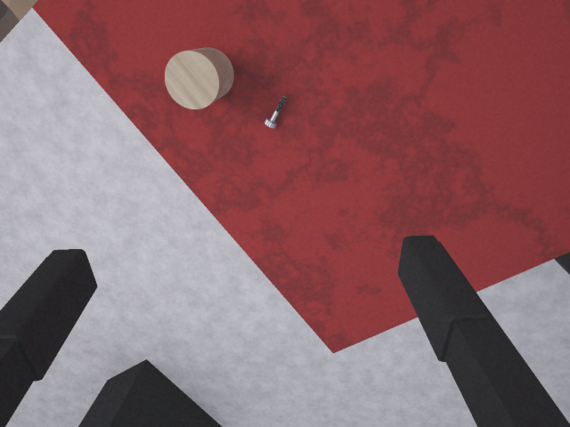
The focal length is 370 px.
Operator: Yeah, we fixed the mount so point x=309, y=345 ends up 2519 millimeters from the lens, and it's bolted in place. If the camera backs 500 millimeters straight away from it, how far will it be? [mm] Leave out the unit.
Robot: 3019
